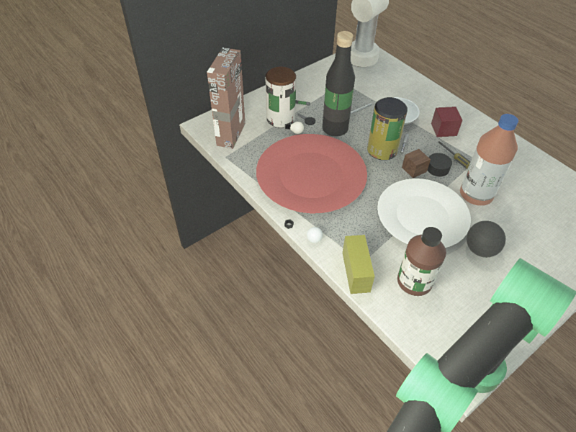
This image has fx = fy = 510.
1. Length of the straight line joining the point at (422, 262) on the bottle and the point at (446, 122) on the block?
430 mm
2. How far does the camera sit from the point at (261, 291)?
1610 mm
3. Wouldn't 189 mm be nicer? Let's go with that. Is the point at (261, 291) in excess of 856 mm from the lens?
Yes
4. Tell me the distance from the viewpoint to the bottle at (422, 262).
812 mm
